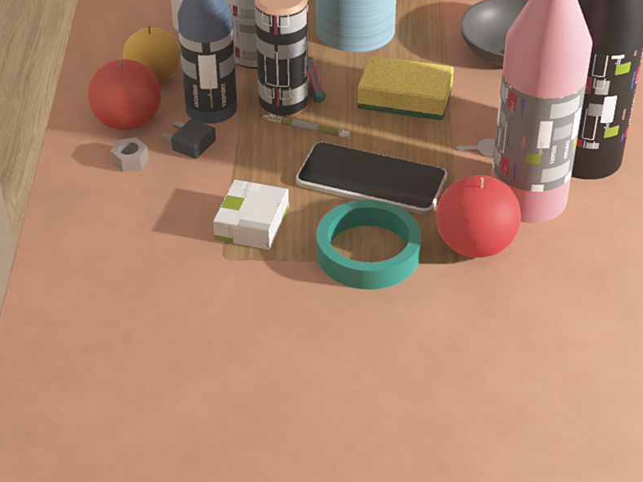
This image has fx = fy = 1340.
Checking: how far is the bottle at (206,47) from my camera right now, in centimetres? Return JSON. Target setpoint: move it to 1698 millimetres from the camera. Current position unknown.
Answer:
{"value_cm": 134.4}
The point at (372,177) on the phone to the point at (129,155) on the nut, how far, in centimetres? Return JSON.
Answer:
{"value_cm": 24.5}
